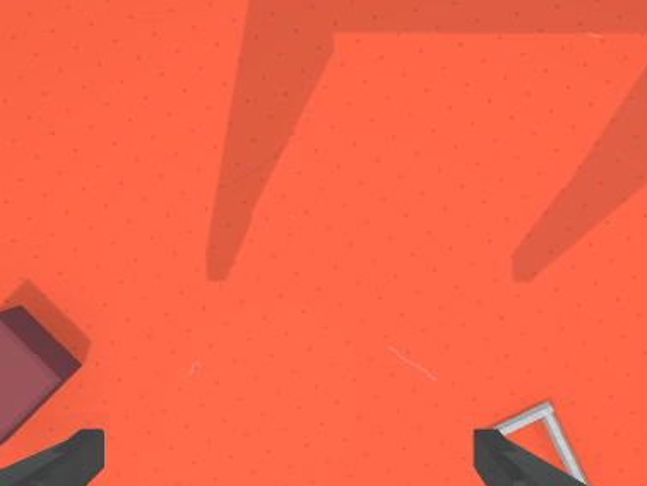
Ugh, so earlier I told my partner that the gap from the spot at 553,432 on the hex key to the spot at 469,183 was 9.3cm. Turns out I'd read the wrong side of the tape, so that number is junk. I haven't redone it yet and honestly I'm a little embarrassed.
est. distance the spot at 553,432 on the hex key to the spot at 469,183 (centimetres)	9.8
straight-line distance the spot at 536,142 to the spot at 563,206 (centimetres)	2.6
